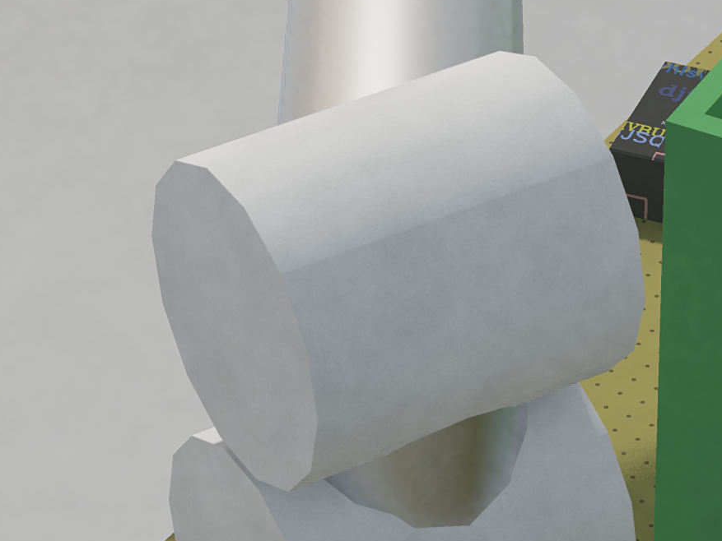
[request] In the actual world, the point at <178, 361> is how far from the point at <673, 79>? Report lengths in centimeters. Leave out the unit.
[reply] 120.7
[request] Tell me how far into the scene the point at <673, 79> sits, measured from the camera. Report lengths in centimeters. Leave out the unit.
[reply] 151.6
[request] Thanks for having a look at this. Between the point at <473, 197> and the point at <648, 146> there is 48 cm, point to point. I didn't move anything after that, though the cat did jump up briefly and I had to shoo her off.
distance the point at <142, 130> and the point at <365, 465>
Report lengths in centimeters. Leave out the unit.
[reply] 185.1
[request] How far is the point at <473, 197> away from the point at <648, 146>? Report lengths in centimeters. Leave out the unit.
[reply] 48
